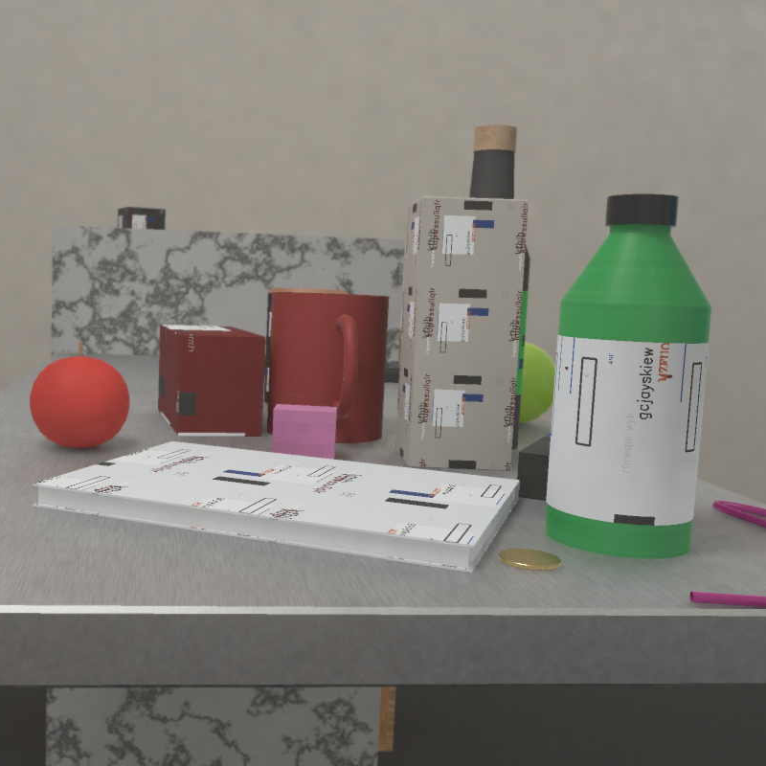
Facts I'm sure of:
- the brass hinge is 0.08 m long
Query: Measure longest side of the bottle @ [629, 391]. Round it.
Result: Approx. 0.16 m
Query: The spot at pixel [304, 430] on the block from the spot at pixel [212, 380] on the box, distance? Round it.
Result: Approx. 0.11 m
